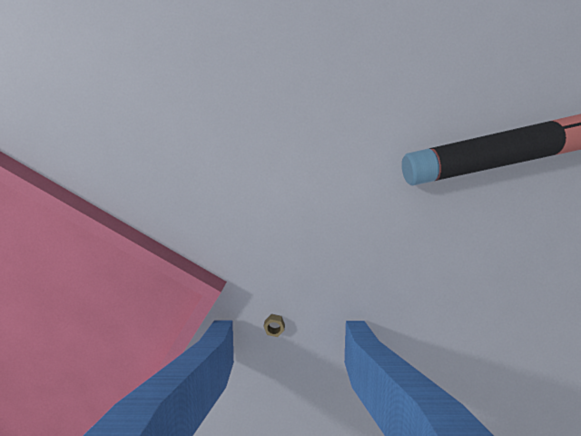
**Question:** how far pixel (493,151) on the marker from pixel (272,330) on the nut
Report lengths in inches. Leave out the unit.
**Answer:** 5

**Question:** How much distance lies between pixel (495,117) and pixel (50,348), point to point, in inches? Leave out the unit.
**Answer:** 9.9

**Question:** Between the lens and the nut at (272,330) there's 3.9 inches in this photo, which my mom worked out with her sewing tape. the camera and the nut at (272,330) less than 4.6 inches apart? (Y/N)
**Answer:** Y

